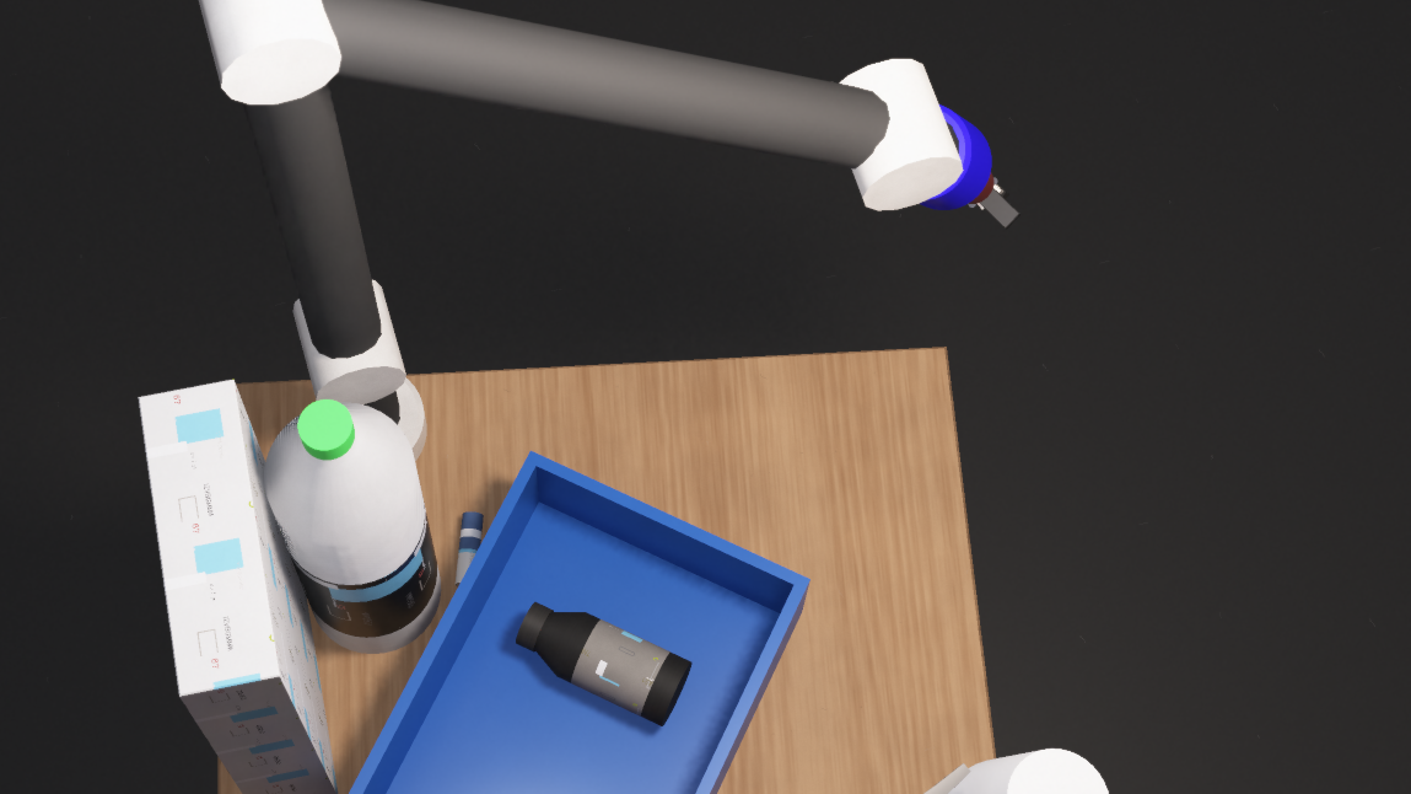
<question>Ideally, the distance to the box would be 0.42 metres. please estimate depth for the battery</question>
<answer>1.61 metres</answer>
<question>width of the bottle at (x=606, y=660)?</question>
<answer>0.04 metres</answer>
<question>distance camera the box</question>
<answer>1.29 metres</answer>
